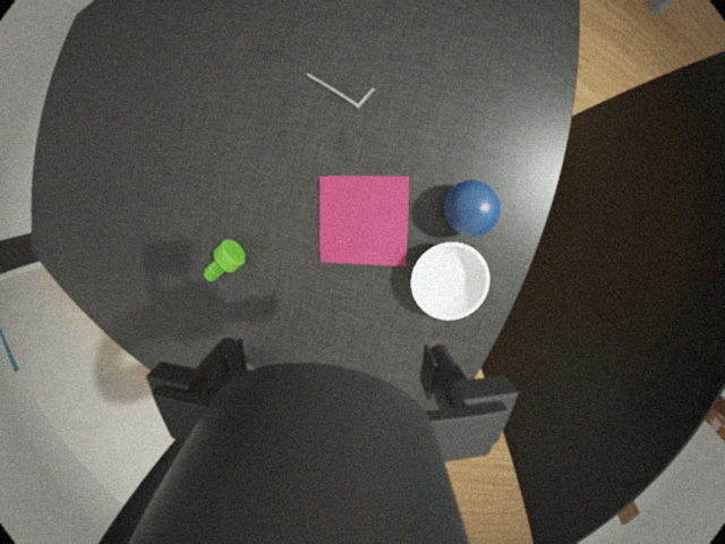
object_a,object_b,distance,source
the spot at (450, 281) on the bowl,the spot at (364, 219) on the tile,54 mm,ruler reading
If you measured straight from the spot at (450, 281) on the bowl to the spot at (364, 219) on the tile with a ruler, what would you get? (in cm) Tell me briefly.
5.4 cm, as you mentioned.
